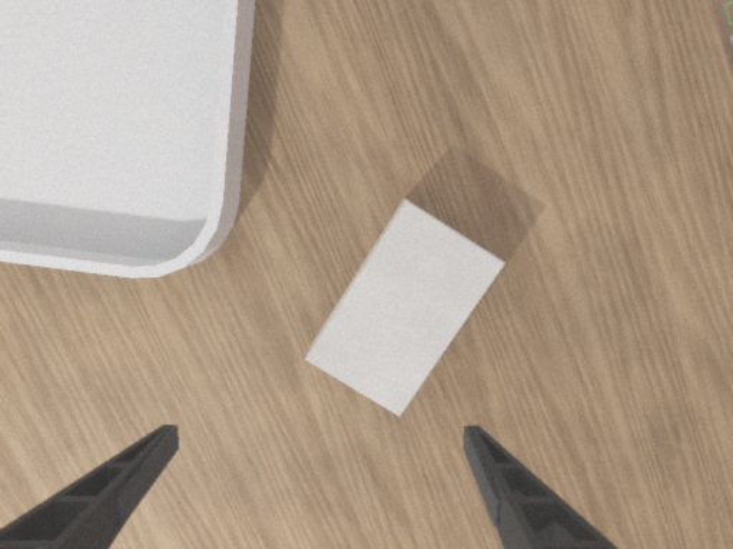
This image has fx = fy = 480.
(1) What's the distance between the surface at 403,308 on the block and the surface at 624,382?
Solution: 150 mm
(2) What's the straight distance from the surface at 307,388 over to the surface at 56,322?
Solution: 159 mm
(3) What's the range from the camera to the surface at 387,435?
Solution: 302 mm
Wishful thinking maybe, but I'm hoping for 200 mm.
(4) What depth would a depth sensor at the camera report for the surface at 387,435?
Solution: 302 mm
